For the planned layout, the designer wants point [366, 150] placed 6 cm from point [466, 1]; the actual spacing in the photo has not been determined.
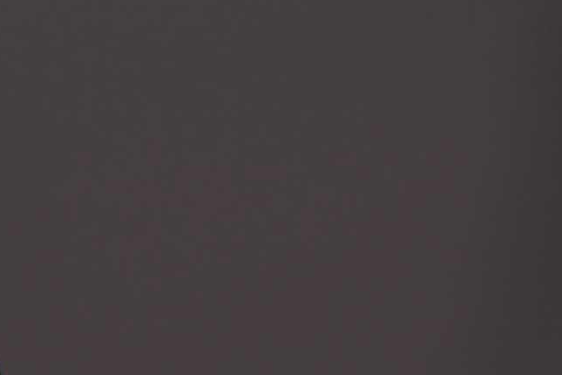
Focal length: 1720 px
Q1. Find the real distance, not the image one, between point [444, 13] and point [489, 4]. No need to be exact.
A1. About 1 cm, straight-line.

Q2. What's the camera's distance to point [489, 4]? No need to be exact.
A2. 41 cm or so.

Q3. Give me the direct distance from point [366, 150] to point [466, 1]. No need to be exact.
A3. ~4 cm

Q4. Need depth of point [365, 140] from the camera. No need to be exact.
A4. I'd estimate 41 cm.

